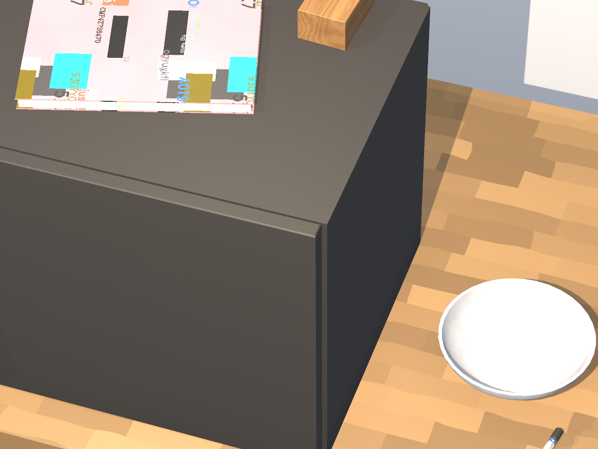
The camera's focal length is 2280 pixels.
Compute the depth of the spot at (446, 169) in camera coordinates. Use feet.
Roughly 6.9 feet.
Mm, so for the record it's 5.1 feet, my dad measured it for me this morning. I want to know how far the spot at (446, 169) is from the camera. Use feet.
5.1 feet.
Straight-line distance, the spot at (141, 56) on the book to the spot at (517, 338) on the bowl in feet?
Roughly 1 foot.
